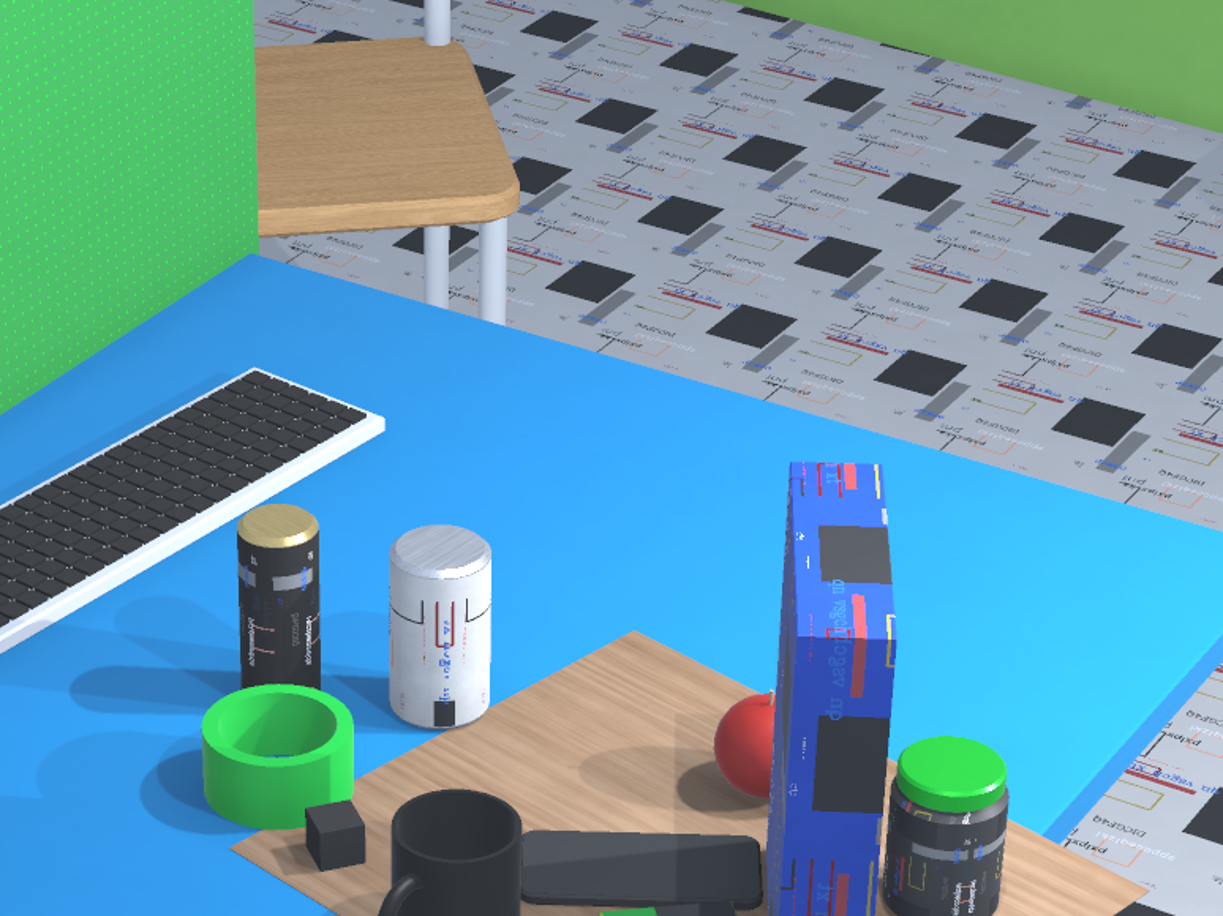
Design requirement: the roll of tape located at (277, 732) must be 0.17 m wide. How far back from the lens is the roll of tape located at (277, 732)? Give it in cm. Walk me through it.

Real size ≈ 9.5 cm
Endpoints: (203, 757), (353, 757)
Size in the image = 353 - 203 = 150 px
Focal length ≈ 3810 px
Distance = focal length * real size / size in the image = 3810 * 9.5 / 150 = 241.3 cm
